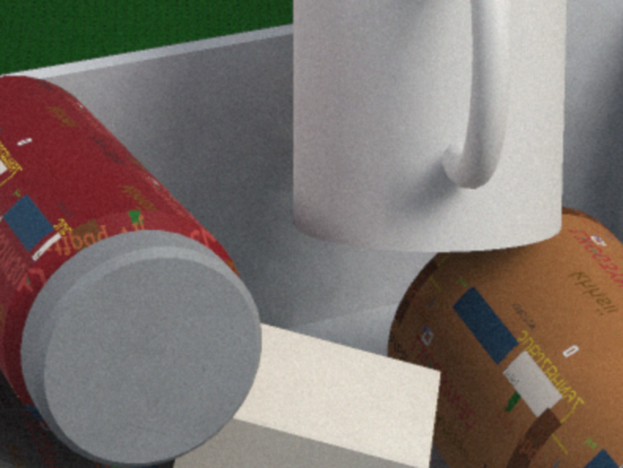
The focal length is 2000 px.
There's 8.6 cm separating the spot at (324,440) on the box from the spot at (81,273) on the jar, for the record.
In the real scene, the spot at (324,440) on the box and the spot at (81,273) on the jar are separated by 8.6 cm, point to point.
